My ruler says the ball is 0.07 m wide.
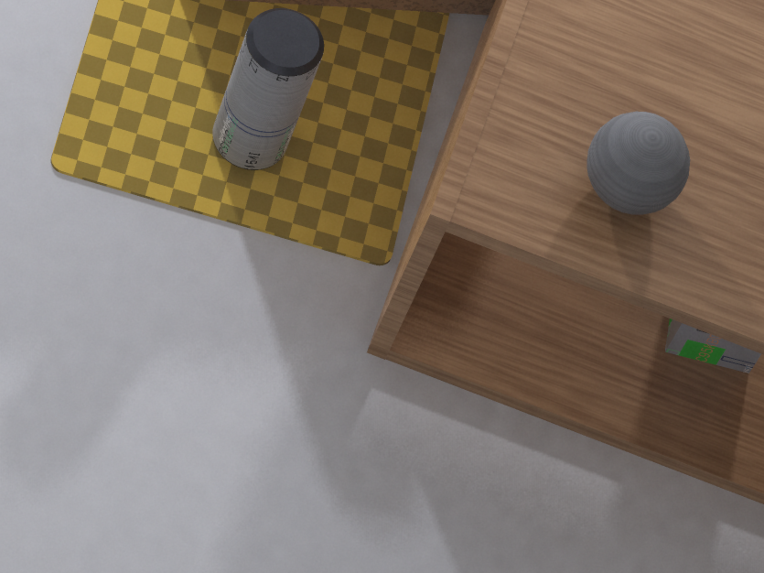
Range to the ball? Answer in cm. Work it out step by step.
Actual size = 7.0 cm (from the question)
Edges: (586, 163), (689, 163)
Size in the image = 689 - 586 = 103 px
Focal length ≈ 3930 px
Depth = focal length · actual size / size in the image = 3930 · 7.0 / 103 = 267.1 cm
